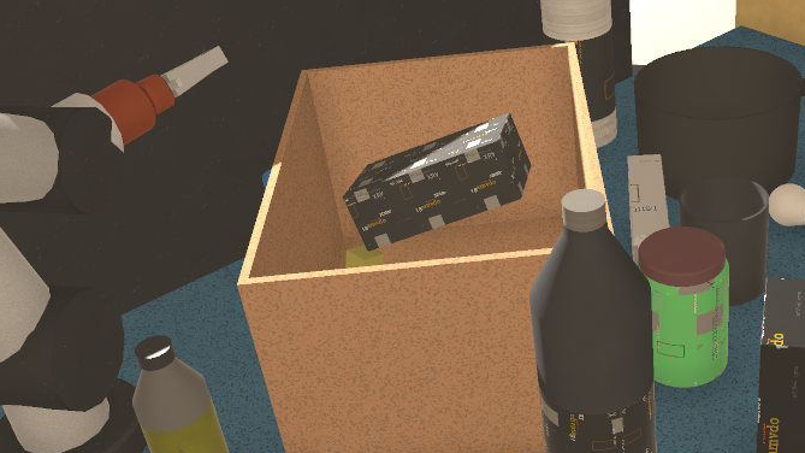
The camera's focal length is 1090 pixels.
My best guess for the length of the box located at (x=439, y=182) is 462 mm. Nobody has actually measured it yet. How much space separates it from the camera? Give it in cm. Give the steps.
True span ≈ 17.9 cm
Opposite edges: (351, 215), (524, 152)
Span in pixels = √((524 - 351)² + (215 - 152)²) = 184 px
Depth = focal length × true span / span in pixels = 1090 × 17.9 / 184 = 106.0 cm
